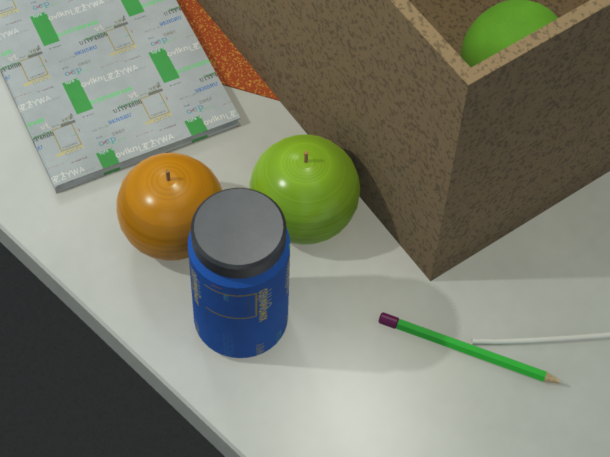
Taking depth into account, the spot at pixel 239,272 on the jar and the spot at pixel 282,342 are 0.118 m apart.
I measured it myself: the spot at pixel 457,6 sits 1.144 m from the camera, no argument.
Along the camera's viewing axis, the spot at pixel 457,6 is 1.144 m out.
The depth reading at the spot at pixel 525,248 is 1.04 m.
